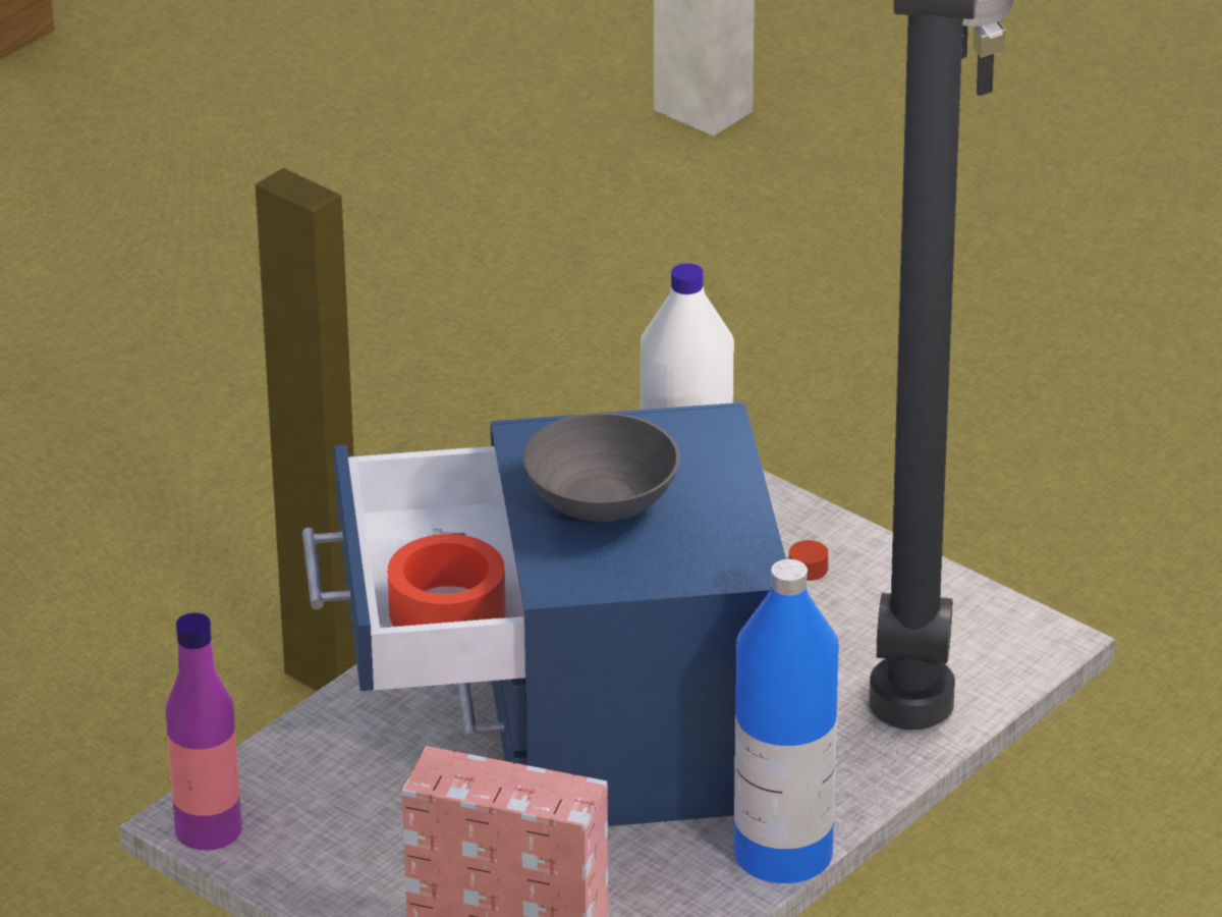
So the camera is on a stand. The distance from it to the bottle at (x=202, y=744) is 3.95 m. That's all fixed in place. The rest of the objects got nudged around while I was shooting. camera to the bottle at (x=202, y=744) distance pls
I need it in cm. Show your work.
Distance from the camera = 395.0 cm (your figure)
There's nothing to calculate: the depth is 395.0 cm.
